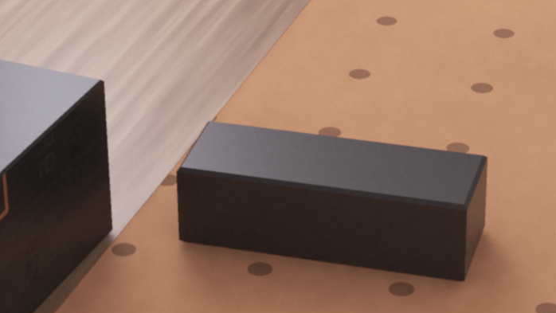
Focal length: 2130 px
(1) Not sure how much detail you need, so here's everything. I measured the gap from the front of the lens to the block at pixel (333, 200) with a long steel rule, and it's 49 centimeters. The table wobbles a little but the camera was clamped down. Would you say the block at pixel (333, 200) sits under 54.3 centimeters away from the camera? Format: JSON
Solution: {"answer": true}
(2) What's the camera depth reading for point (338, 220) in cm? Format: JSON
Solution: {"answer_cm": 49.2}
